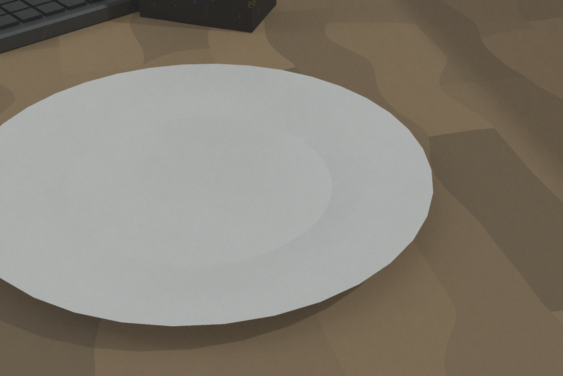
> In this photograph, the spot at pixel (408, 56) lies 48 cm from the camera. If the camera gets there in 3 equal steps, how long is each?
That would be 16 cm.
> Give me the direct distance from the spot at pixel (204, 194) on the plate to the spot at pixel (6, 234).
I get 8 cm.
